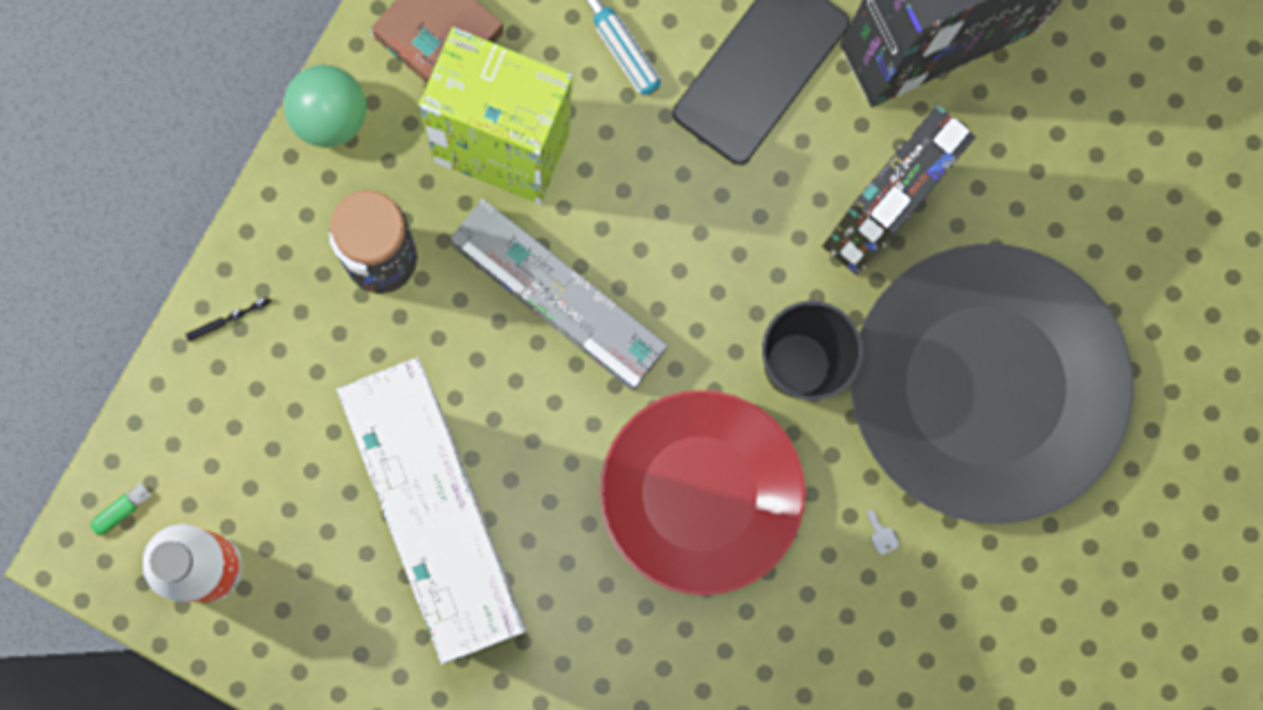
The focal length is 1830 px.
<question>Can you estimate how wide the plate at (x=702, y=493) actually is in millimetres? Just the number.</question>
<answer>162</answer>
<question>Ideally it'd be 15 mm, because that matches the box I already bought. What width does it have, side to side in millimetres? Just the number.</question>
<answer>162</answer>
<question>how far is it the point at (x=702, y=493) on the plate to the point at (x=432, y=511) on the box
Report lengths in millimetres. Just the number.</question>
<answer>368</answer>
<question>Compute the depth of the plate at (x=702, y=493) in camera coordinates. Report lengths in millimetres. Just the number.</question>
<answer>1477</answer>
